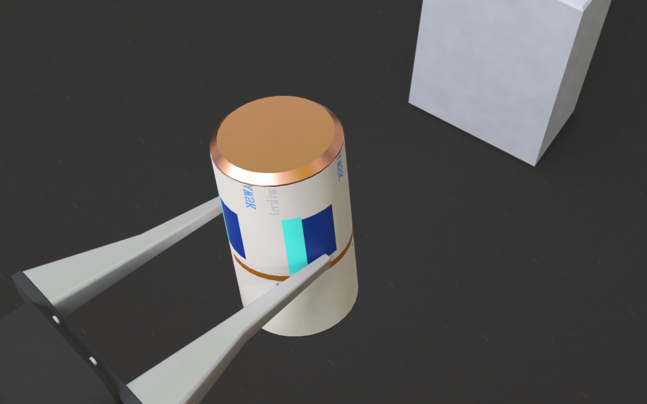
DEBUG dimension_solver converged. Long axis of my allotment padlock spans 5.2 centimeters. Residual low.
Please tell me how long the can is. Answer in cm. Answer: 13.2
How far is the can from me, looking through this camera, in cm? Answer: 49.3
